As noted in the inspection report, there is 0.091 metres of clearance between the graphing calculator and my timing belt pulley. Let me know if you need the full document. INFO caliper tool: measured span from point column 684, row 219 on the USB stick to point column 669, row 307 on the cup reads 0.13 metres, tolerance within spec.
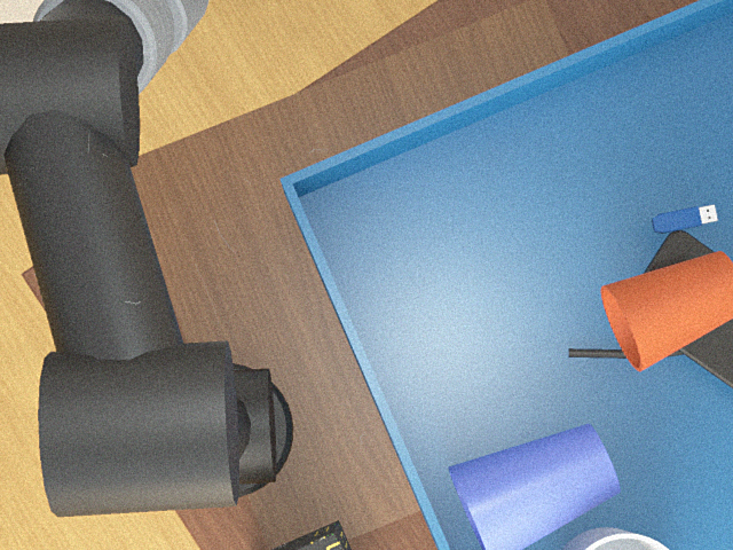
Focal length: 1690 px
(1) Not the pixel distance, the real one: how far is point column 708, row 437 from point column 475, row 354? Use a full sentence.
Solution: The vector from point column 708, row 437 to point column 475, row 354 has a length of 0.252 metres.
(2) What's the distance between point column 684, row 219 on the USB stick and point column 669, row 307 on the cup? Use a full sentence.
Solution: From point column 684, row 219 on the USB stick to point column 669, row 307 on the cup it is 0.13 metres.
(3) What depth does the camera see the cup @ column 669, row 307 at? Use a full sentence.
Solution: The camera is separated from the cup @ column 669, row 307 by 1.601 metres.
